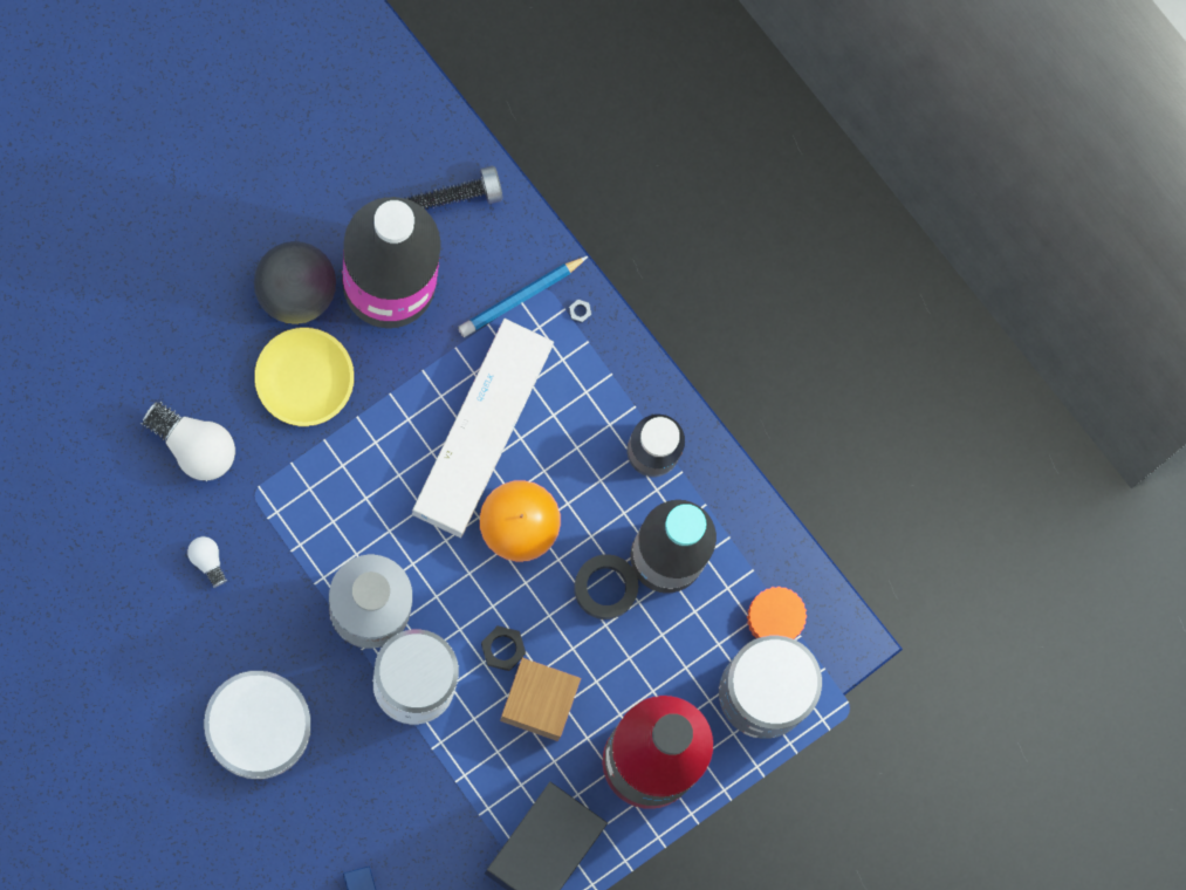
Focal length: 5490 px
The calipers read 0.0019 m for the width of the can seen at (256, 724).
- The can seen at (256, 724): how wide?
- 0.0019 m can't be right. It looks like about 0.08 m.
